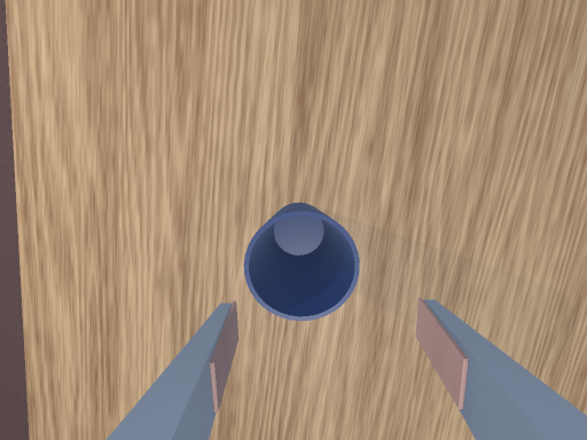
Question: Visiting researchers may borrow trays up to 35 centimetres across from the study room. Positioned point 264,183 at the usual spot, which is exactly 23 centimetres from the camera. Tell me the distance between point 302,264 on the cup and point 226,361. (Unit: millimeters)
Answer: About 143 mm

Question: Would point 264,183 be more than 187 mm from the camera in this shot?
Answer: Yes

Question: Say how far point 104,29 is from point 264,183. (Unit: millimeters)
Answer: About 133 mm

